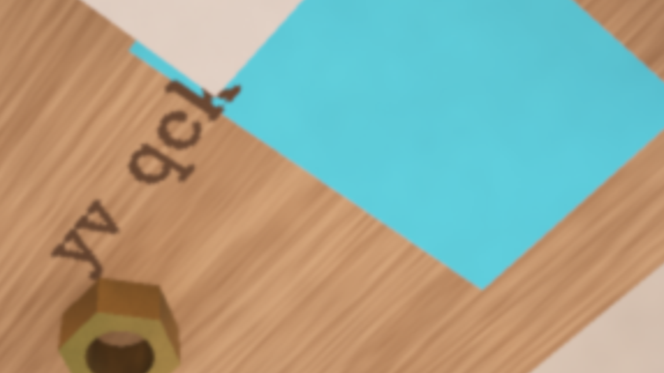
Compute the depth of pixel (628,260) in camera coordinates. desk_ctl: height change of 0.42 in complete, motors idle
9.8 in
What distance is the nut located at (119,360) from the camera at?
9.2 in
